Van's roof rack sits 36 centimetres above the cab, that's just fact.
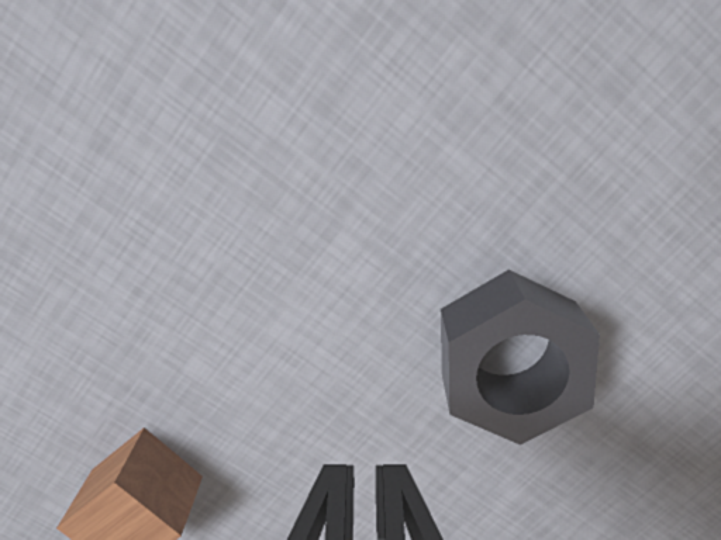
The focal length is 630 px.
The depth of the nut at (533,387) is 18 centimetres.
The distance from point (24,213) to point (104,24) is 6 centimetres.
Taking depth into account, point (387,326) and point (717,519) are 13 centimetres apart.
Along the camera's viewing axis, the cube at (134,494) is 18 centimetres out.
